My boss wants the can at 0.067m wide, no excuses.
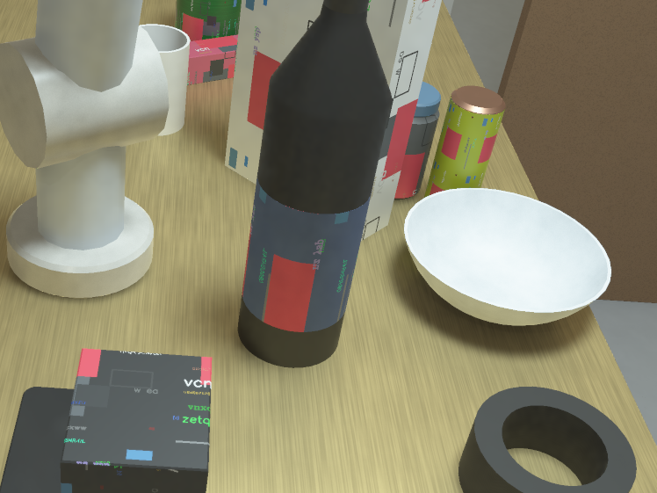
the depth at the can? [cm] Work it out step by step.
True size: about 5.2 cm
Edge pixels: (439, 139), (491, 152)
Apparent size = sqrt((491 - 439)^2 + (152 - 139)^2) = 54 px
Focal length: about 950 px
Depth = focal length * true size / apparent size = 950 * 5.2 / 54 = 91.5 cm
